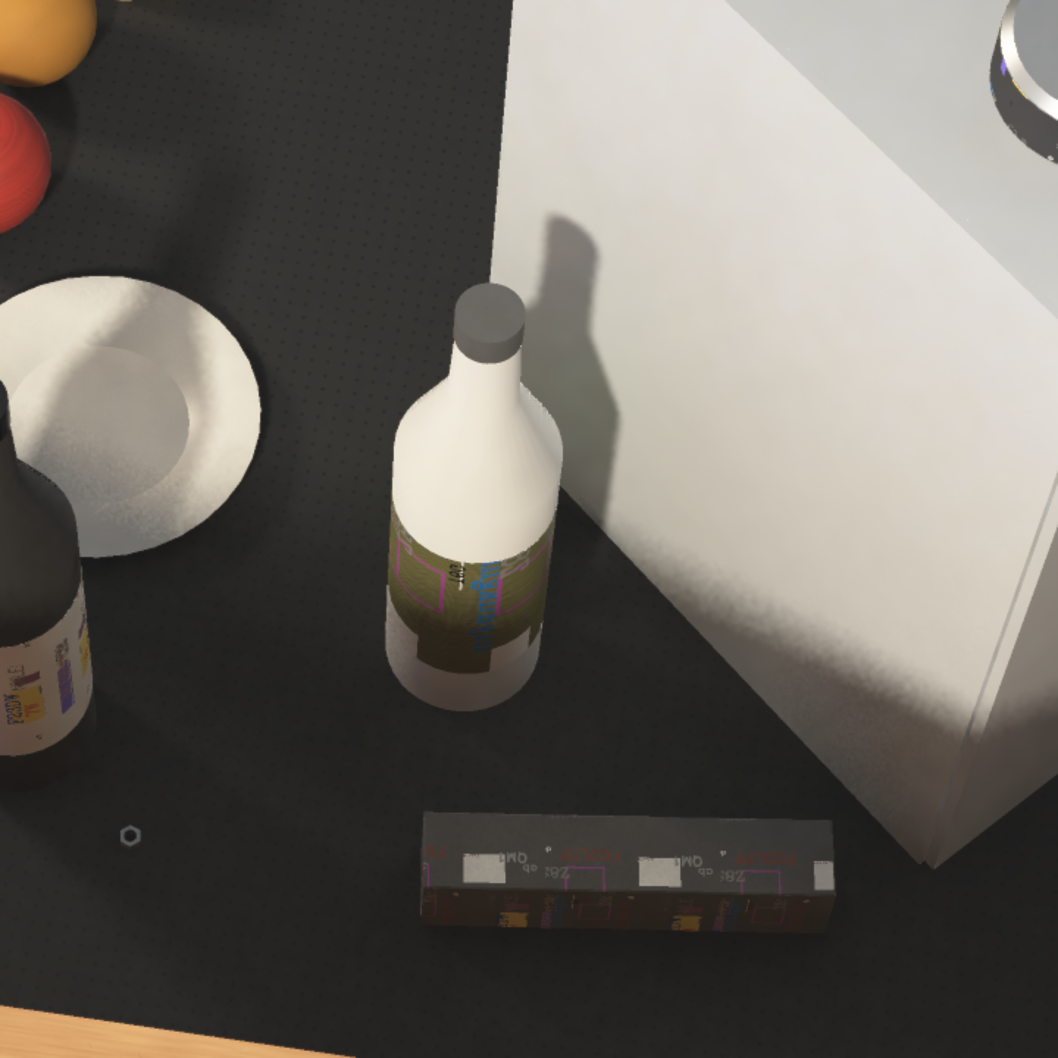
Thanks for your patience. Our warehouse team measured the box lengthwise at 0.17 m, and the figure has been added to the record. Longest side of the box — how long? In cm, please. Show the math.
Physical size = 17.0 cm, as given
So the length is 17.0 cm.
